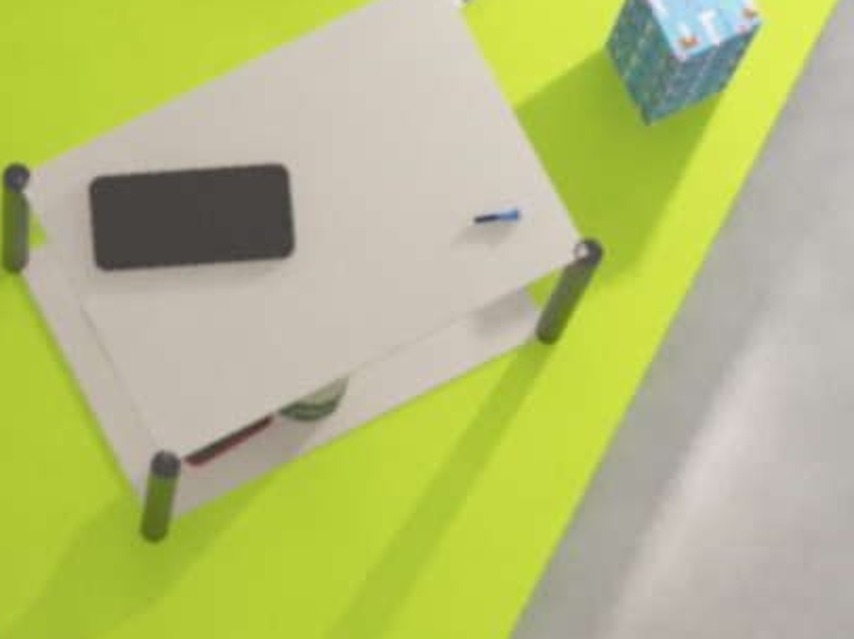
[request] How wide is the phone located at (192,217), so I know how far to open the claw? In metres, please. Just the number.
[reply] 0.07
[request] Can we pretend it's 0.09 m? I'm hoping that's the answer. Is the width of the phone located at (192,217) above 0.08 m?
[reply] nope
